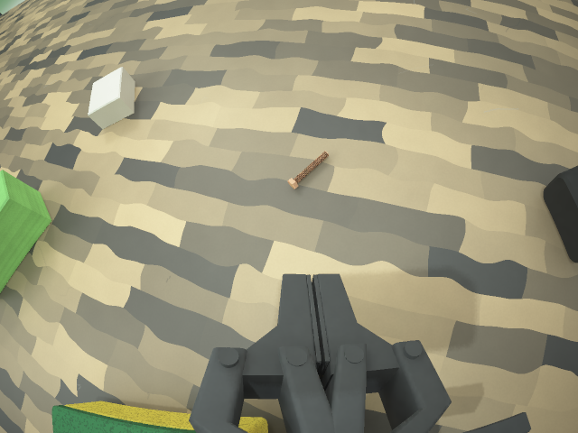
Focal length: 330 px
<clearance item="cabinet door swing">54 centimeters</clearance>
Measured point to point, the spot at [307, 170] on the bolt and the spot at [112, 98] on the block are 13.1 centimeters apart.
